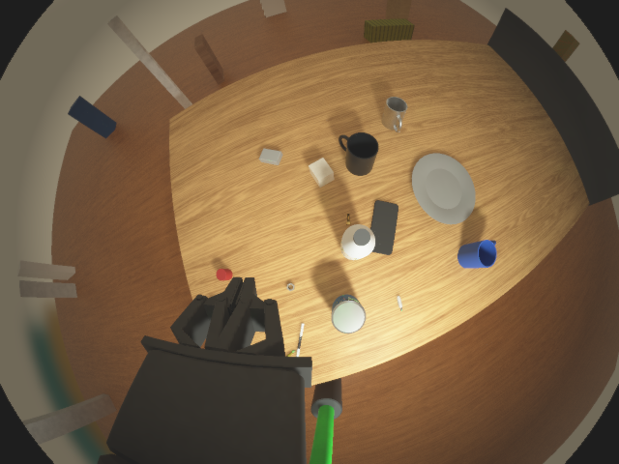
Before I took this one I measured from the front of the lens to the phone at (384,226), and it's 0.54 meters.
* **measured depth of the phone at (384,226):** 0.54 meters
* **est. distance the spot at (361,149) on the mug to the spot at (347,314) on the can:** 0.442 meters
